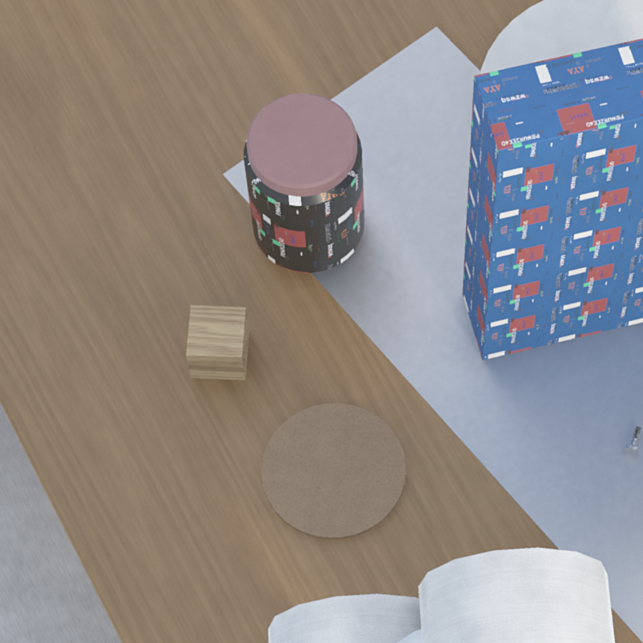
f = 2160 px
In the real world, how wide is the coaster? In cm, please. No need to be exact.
10 centimeters
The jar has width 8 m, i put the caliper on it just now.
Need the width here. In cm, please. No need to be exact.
It looks closer to 8 centimeters, so I'd double-check that 8 m.
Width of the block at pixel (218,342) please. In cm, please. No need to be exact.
4 centimeters
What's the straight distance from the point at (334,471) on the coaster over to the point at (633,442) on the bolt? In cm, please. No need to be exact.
21 centimeters
